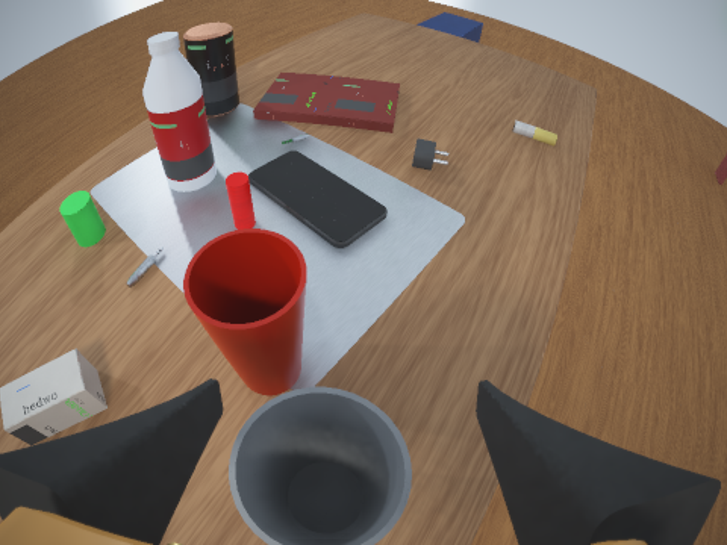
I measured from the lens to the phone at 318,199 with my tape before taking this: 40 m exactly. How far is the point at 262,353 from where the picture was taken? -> approximately 21.8 cm
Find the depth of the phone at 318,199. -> About 40.5 cm, going by the photo. Is 40 m a typo?
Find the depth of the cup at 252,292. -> approximately 26.5 cm
